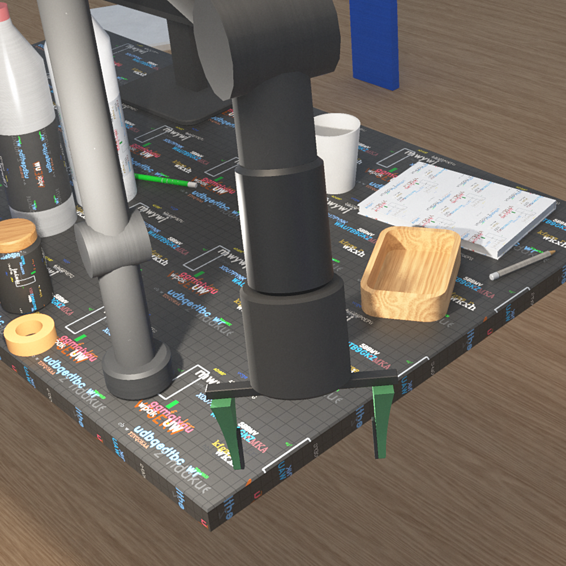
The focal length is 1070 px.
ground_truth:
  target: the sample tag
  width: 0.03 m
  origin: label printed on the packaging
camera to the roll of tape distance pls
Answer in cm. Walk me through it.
True span: about 5.8 cm
Opposite edges: (5, 341), (55, 328)
Span in pixels = sqrt((55 - 5)^2 + (341 - 328)^2) = 52 px
Depth = focal length * true span / span in pixels = 1070 * 5.8 / 52 = 119.3 cm
